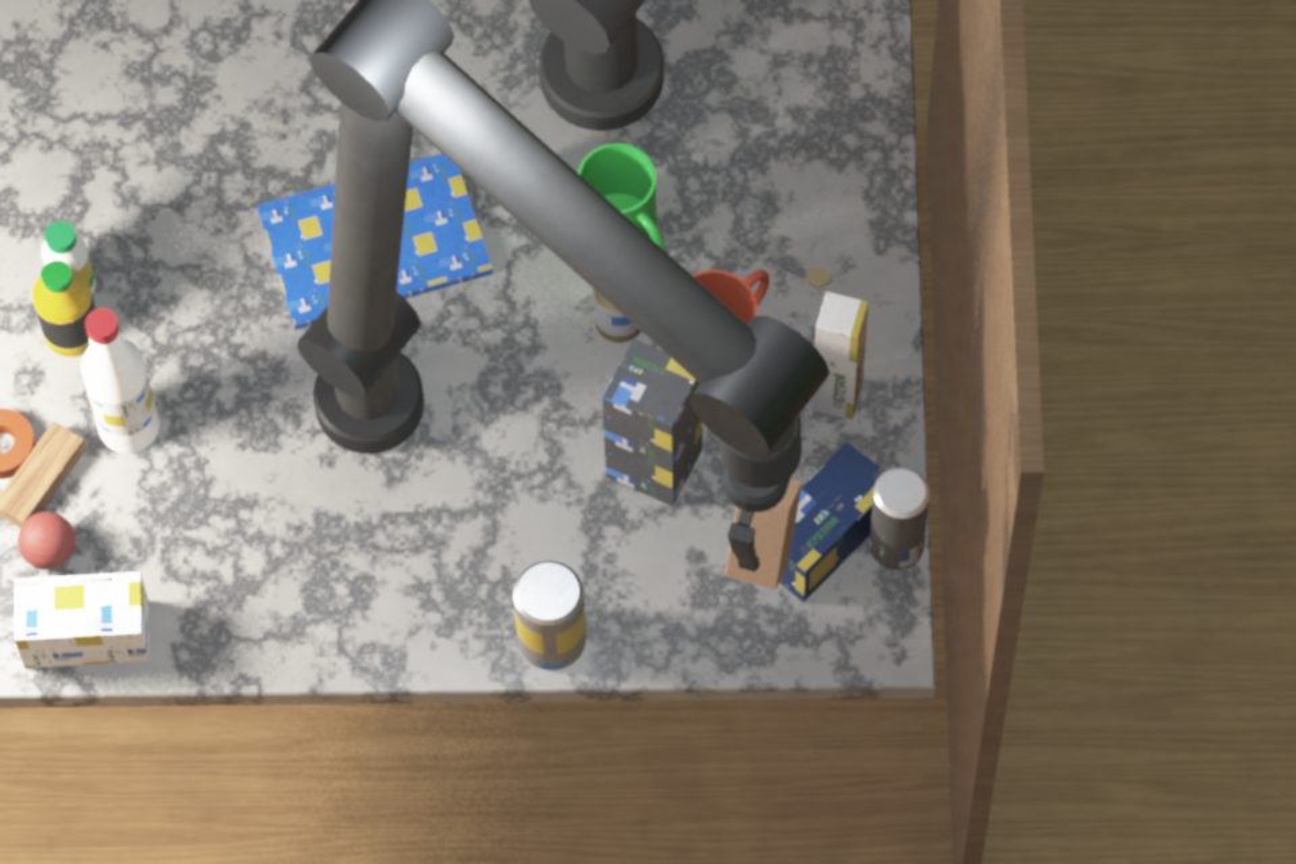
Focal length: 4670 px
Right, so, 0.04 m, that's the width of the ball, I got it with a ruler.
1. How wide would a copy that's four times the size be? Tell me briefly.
Going by the figure you gave, it's 0.16 m.
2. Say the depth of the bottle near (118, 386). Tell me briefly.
Depth: 3.2 m.
